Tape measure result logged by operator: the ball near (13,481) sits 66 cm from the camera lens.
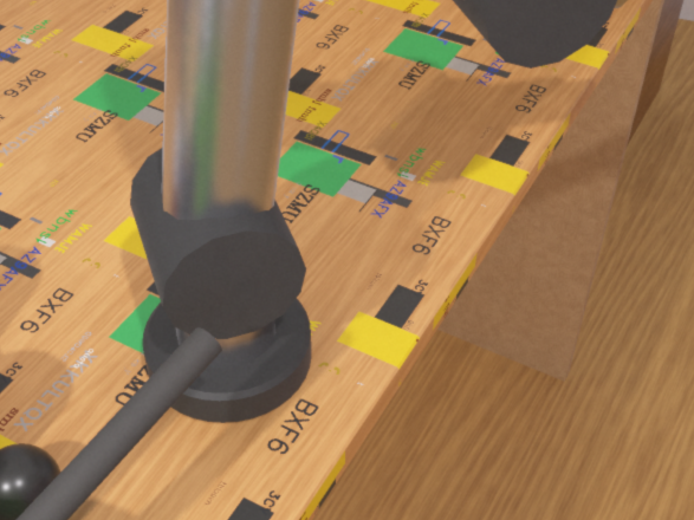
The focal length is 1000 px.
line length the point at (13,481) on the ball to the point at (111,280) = 24.3 cm
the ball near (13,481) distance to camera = 66 cm
